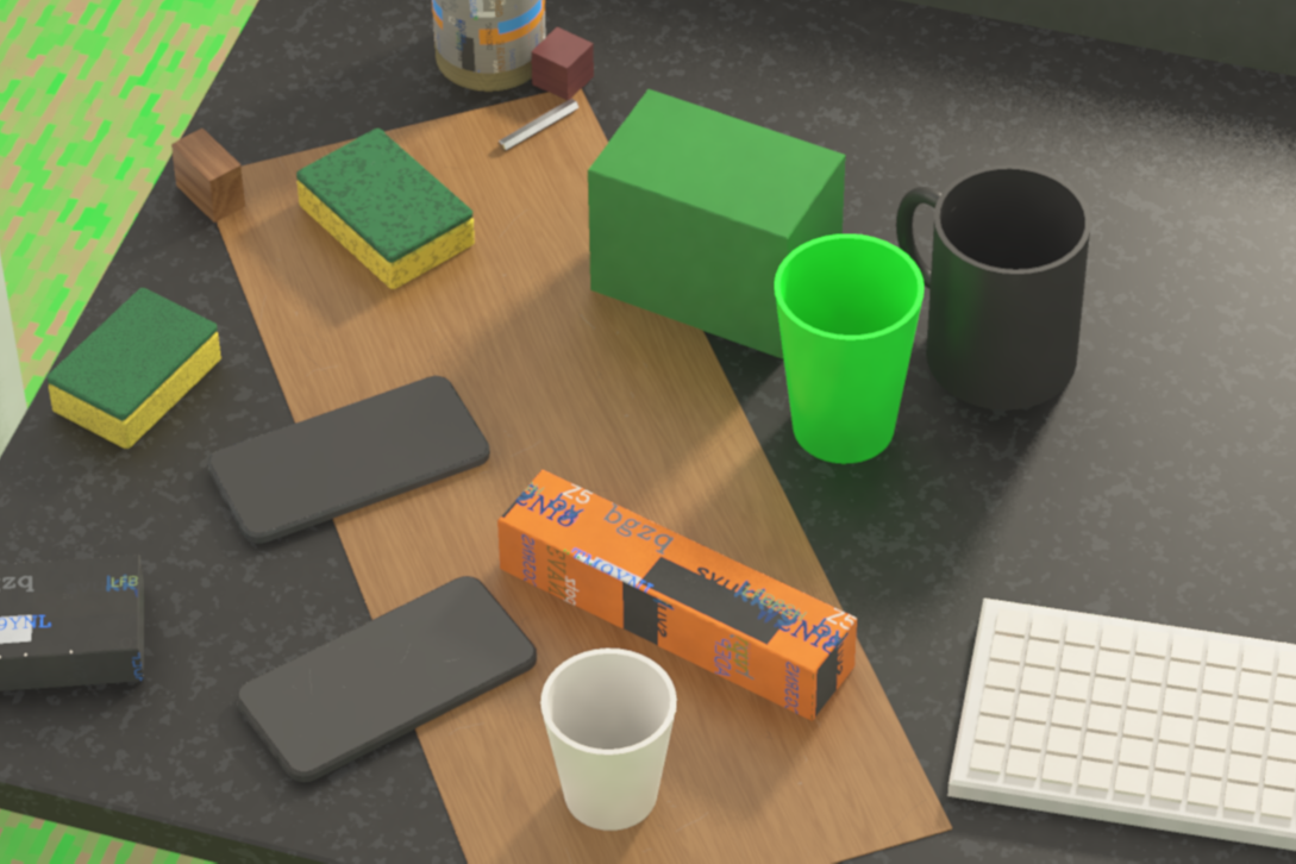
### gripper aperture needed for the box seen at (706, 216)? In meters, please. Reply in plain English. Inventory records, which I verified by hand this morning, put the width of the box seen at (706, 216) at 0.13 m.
Width-wise, the box seen at (706, 216) comes in at 0.13 m.

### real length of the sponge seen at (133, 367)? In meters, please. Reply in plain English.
The span of the sponge seen at (133, 367) along its longest direction is 0.09 m.

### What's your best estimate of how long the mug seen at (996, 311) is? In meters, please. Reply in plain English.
Along its longest axis, the mug seen at (996, 311) measures 0.14 m.

